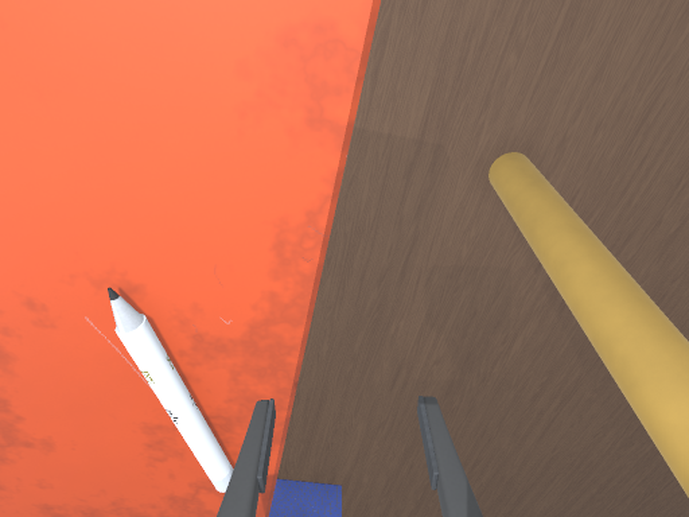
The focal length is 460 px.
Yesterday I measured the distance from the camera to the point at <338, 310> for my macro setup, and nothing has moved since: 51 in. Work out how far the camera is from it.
According to the information above, 51 in.
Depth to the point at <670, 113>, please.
It's 39 in away.
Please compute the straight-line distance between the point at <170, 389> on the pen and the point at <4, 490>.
I get 5.3 in.
